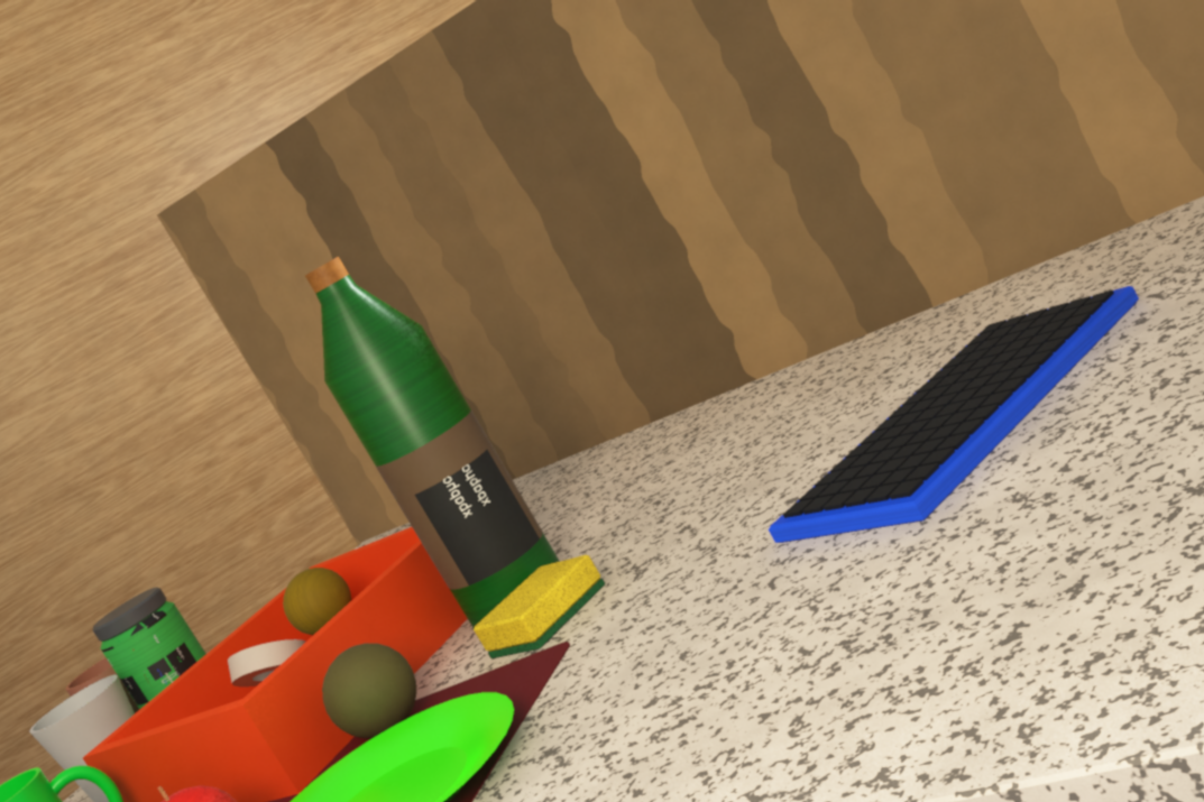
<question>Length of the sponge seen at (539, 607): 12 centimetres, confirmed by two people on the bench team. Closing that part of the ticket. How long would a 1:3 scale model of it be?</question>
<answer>4 centimetres</answer>
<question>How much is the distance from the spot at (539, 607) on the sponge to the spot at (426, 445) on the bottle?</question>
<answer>18.7 centimetres</answer>
